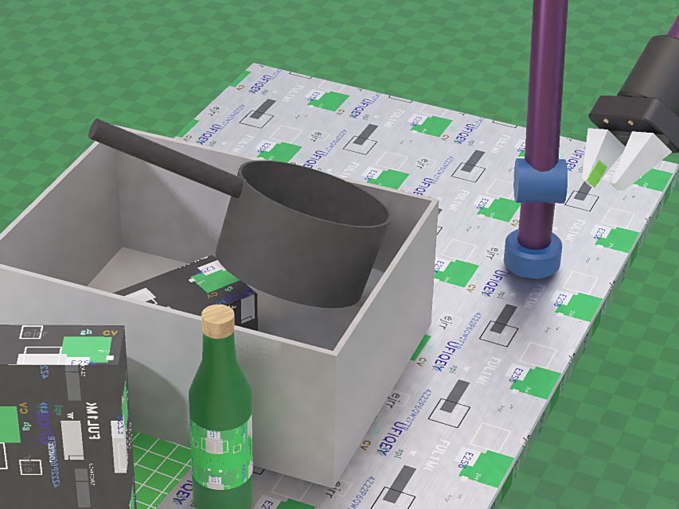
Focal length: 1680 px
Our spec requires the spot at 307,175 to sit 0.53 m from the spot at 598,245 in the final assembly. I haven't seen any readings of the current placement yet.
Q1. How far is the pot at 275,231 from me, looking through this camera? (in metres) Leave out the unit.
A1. 1.72

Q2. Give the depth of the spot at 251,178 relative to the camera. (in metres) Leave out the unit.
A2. 1.83

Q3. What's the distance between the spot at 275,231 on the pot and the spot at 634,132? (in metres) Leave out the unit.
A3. 0.4

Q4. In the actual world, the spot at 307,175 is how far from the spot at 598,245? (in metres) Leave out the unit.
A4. 0.42

